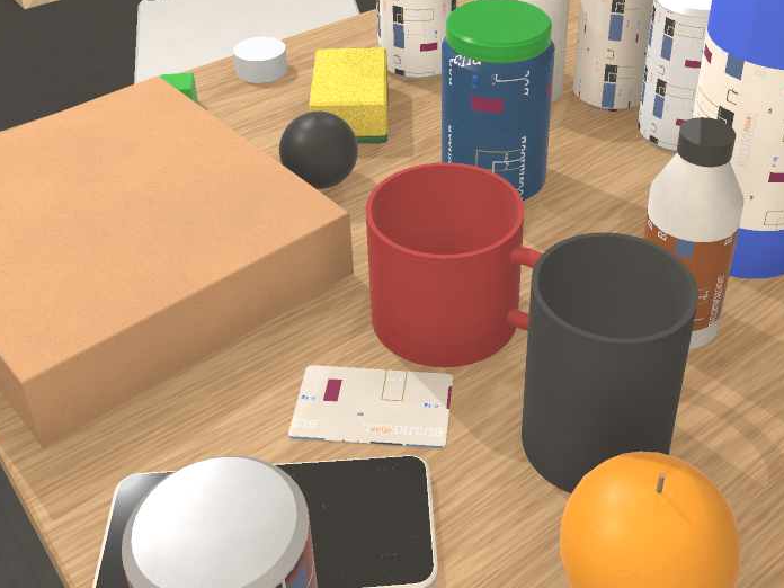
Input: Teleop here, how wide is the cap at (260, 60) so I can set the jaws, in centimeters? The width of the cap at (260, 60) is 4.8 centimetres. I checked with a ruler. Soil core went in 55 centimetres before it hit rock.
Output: Edge to edge, the cap at (260, 60) spans 4.8 centimetres.
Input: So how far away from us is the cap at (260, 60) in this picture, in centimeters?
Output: Measured from the camera, the cap at (260, 60) is 94 centimetres away.
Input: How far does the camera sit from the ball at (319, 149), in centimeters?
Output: Seen from the camera, the ball at (319, 149) lies at a depth of 77.1 centimetres.
